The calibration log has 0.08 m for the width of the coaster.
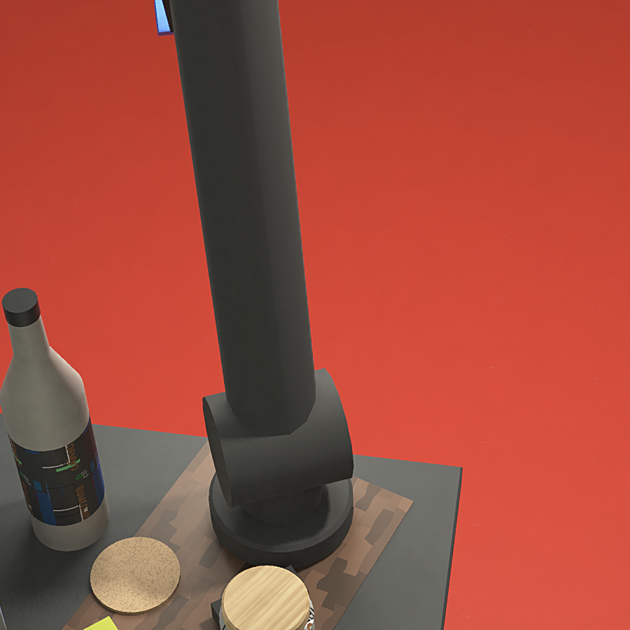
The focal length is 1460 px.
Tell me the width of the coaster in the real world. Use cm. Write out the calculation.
Real size = 8.0 cm (your figure)
So the width is 8.0 cm.
